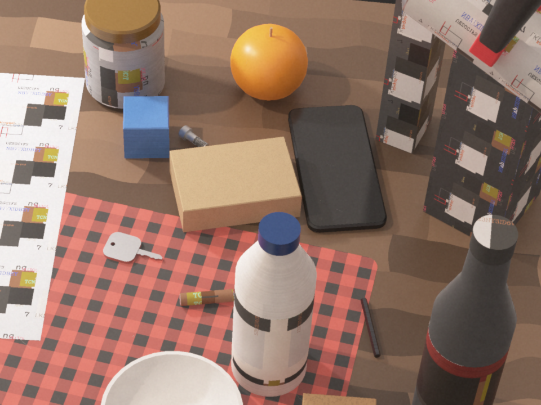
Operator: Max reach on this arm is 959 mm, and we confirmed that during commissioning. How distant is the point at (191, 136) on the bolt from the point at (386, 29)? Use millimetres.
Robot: The 3D distance between the point at (191, 136) on the bolt and the point at (386, 29) comes to 243 mm.
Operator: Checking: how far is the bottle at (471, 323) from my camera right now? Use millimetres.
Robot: The range from the camera to the bottle at (471, 323) is 1035 mm.
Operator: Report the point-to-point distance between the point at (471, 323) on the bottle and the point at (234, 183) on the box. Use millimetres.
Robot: Measured in 3D, the distance from the point at (471, 323) on the bottle to the point at (234, 183) on the box is 312 mm.
